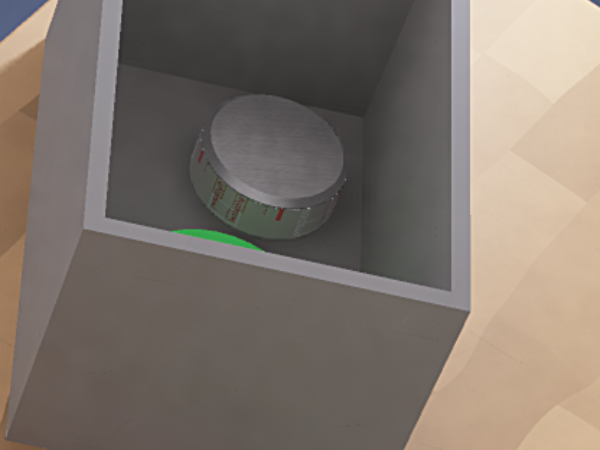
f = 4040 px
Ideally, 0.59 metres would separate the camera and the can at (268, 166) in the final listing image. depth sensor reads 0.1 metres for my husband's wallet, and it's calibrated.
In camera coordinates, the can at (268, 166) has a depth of 2.24 metres.
